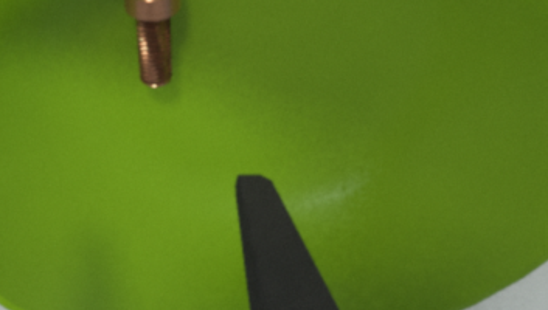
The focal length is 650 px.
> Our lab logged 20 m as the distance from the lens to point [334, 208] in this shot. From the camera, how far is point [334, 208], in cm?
That 20 m doesn't fit this picture. I'd estimate 19.7 centimetres.
